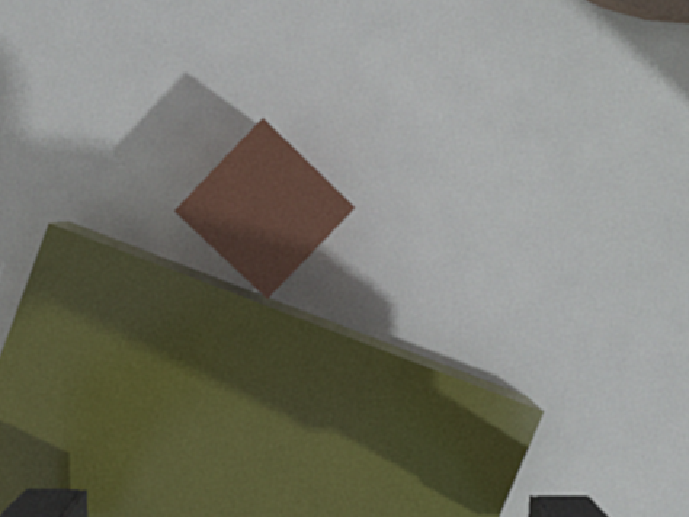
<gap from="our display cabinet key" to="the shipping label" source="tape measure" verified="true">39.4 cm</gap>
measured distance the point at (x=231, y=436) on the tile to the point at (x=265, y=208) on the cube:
4.3 cm
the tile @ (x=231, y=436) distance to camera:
10.3 cm
